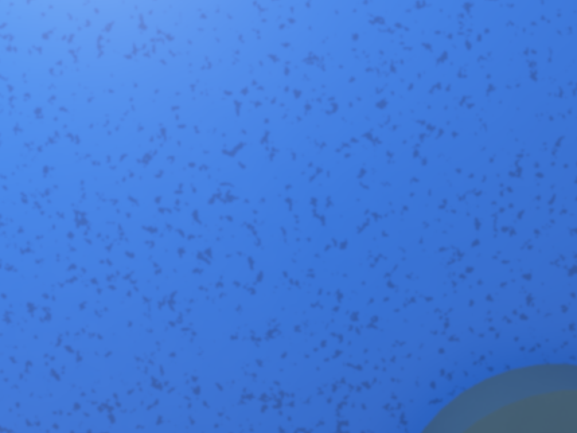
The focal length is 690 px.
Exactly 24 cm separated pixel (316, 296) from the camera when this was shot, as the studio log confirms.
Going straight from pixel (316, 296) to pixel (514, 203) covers 7.5 cm.
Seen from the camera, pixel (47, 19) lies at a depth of 23.1 cm.
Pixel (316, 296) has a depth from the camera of 24 cm.
